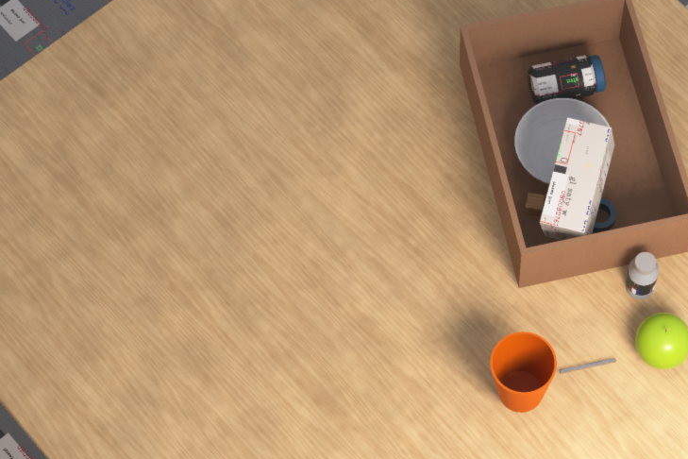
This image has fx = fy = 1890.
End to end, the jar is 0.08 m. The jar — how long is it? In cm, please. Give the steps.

Physical size = 8.0 cm, as given
There's nothing to calculate: the length is 8.0 cm.
